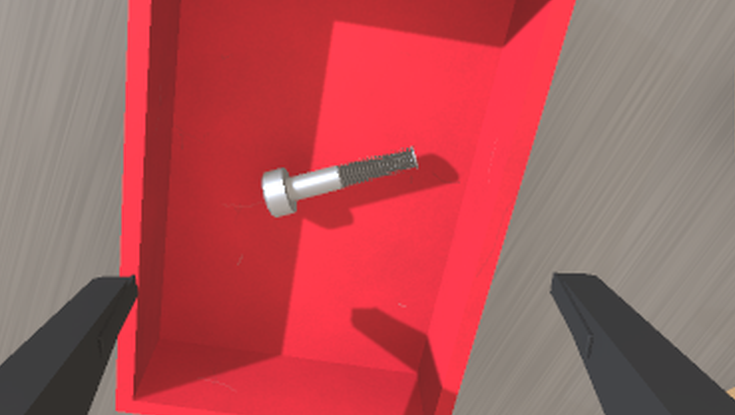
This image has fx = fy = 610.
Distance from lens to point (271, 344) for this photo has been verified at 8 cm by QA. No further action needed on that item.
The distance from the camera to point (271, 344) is 8 cm.
